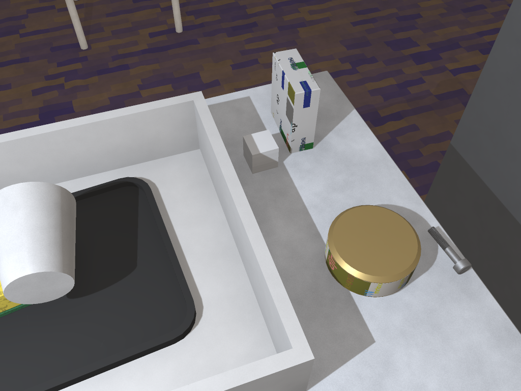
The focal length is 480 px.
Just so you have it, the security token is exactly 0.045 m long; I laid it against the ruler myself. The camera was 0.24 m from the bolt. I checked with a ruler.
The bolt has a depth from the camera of 0.24 m.
